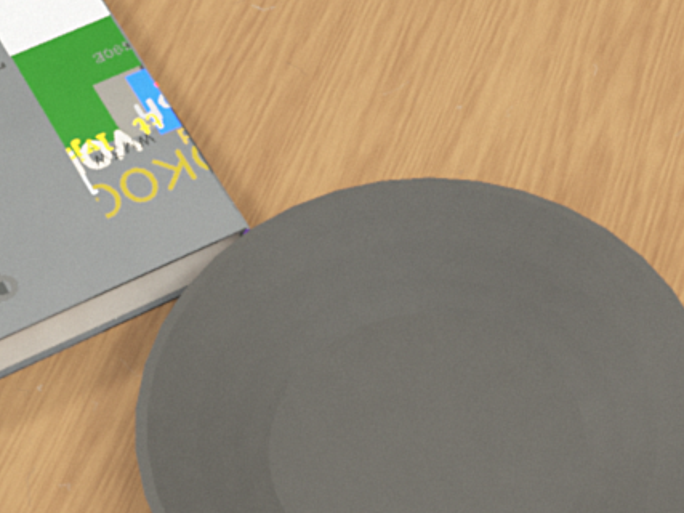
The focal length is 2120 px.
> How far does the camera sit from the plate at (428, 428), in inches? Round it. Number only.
22
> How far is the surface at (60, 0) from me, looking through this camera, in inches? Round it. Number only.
25
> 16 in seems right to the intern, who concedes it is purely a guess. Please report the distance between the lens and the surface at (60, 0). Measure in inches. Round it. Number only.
25
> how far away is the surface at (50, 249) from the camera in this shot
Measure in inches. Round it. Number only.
23
